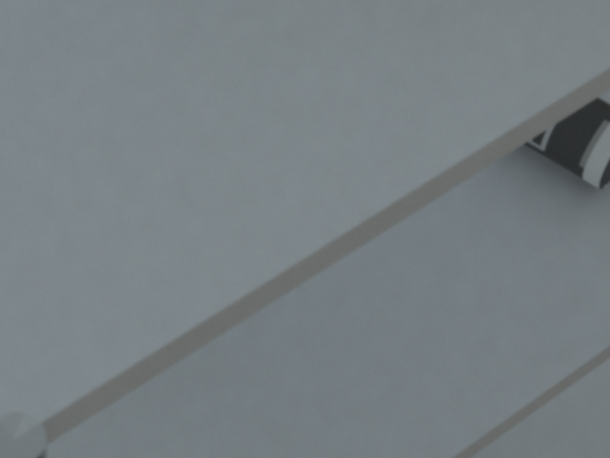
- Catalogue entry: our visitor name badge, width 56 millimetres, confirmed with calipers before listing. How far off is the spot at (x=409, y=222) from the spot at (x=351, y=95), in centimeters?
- 19.2 cm
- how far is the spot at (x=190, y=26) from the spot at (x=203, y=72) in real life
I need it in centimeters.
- 1.4 cm
